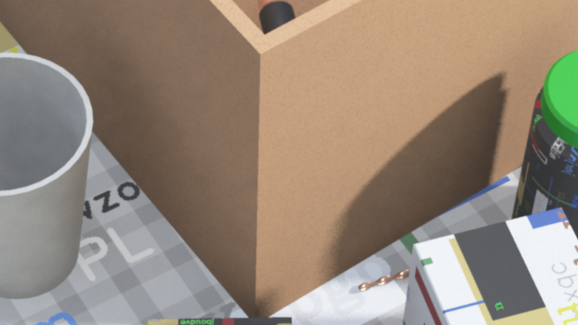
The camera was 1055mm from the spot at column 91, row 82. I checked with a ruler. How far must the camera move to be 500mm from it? 555mm
